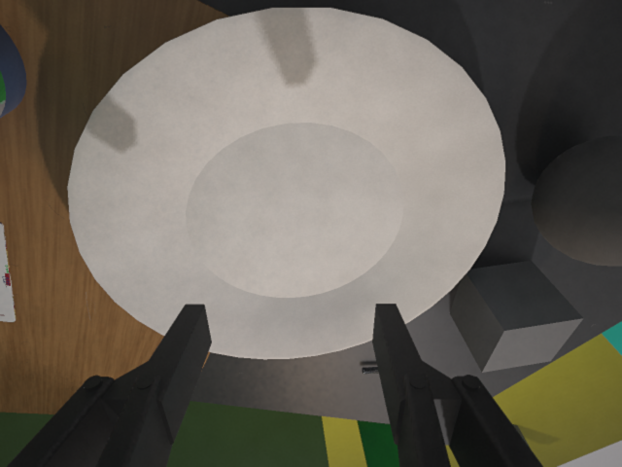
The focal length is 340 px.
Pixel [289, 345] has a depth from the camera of 24 centimeters.
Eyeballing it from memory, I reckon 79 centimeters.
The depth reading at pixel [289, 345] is 24 centimeters.
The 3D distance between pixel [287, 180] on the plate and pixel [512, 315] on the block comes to 17 centimeters.
